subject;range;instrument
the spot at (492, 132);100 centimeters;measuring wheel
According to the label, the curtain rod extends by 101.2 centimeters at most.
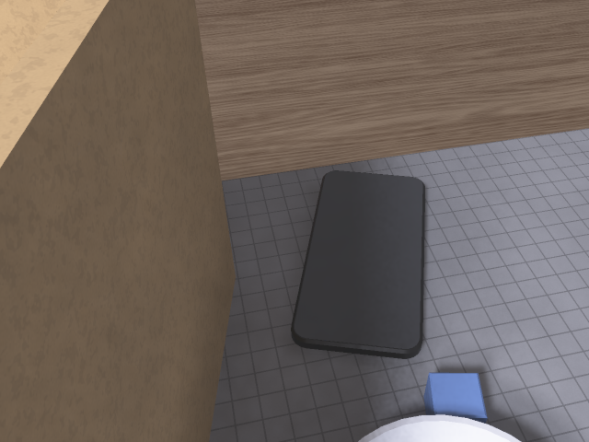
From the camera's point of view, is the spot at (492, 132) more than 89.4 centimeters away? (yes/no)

yes

